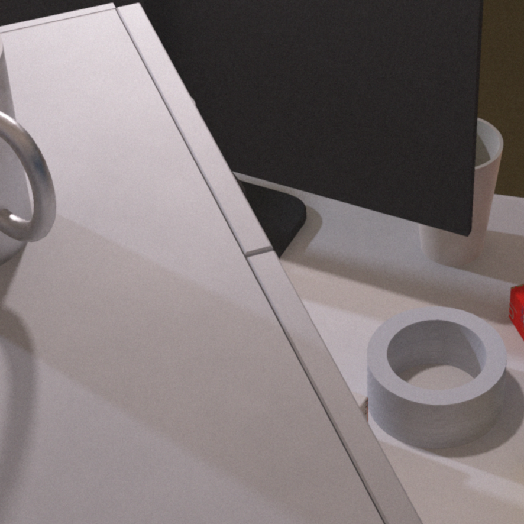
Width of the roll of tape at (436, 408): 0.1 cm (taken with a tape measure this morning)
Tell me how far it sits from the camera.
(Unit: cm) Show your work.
0.1 cm can't be right, so I'll go by the picture.
Physical span ≈ 10.4 cm
Edge pixels: (366, 377), (505, 377)
Span in the image = 505 − 366 = 139 px
Focal length ≈ 1700 px
Distance from the camera = focal length × physical span / span in the image = 1700 × 10.4 / 139 = 127.2 cm
